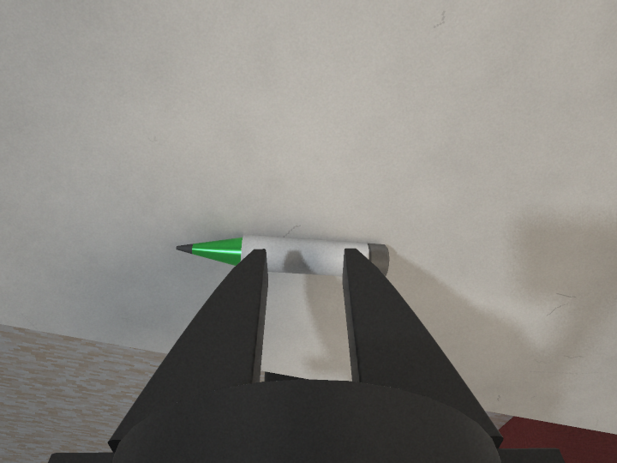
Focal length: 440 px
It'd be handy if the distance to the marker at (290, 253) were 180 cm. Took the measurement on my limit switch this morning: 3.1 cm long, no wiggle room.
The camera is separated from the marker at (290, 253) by 17.5 cm.
